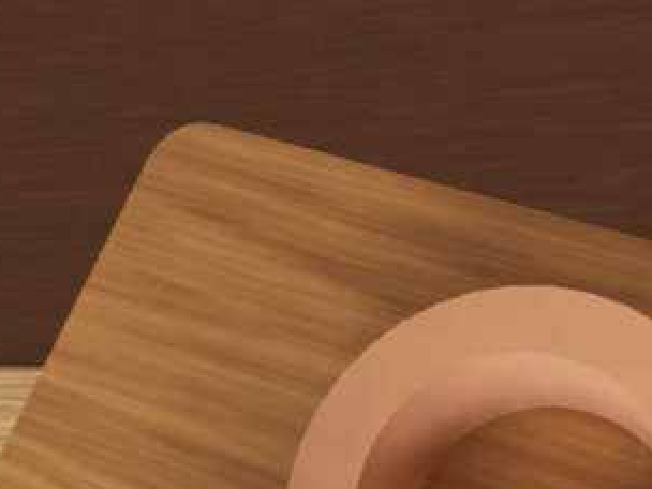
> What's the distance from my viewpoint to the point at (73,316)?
14.4 inches.
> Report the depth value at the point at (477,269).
12.9 inches.
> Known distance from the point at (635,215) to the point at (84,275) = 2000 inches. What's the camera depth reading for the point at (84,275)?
52.8 inches.
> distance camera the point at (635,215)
45.3 inches.
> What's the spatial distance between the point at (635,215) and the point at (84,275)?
It looks closer to 24.6 inches, so I'd double-check that 2000 inches.
